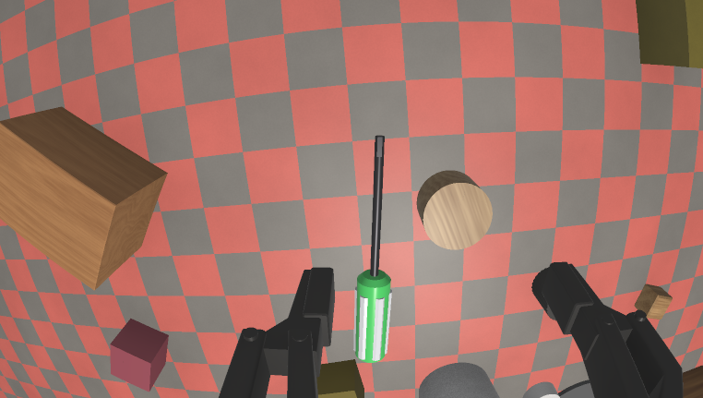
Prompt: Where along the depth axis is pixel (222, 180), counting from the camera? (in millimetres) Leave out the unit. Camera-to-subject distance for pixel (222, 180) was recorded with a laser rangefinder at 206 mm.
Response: 206

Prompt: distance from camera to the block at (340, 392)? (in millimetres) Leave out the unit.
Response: 216

